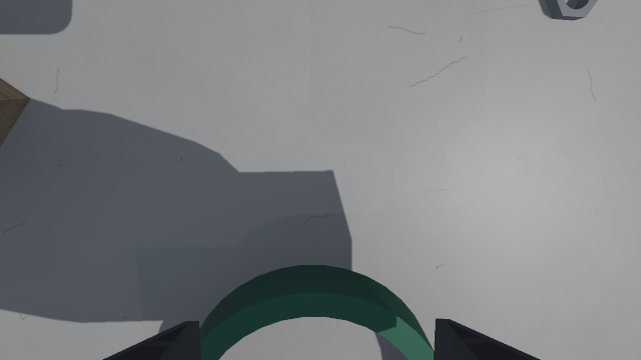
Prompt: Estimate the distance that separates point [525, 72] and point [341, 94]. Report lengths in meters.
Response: 0.063 metres

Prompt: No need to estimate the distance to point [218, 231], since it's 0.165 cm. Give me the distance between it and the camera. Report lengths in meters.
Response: That 0.165 cm doesn't fit this picture. I'd estimate 0.165 metres.

